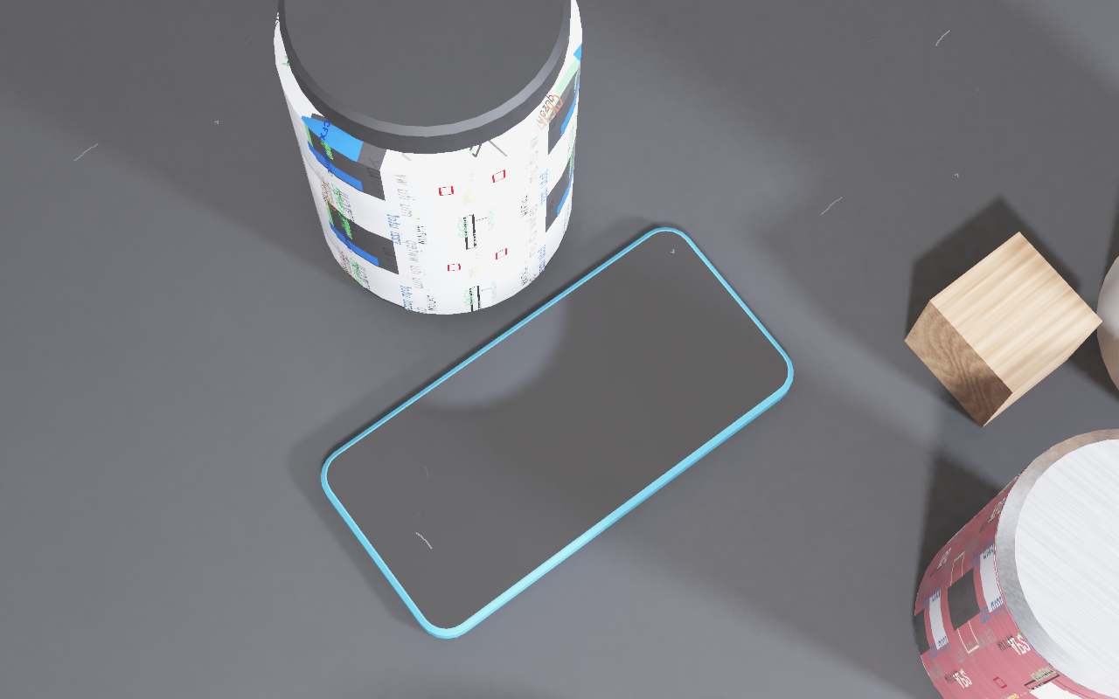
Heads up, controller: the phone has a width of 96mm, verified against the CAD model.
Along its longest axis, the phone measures 198mm.
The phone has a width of 96mm.
